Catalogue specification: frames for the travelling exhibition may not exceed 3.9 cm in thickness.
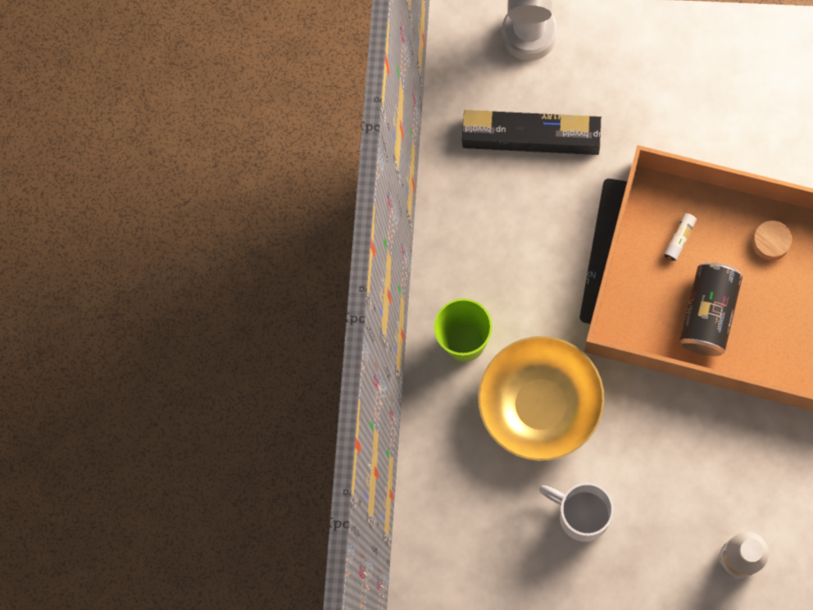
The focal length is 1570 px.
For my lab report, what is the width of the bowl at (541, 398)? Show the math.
Distance ≈ 220.6 cm
Opposite edges: (479, 398), (603, 398)
Apparent size = 603 − 479 = 124 px
Physical size = distance × apparent size / focal length = 220.6 × 124 / 1570 = 17.4 cm
